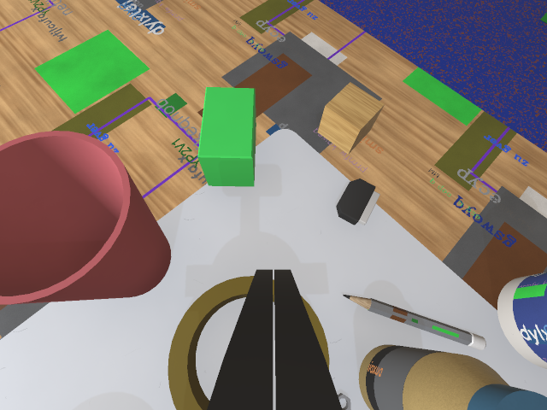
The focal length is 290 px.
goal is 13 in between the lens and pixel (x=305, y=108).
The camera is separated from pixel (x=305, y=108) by 11 in.
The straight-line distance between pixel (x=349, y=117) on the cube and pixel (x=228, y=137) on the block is 4 in.
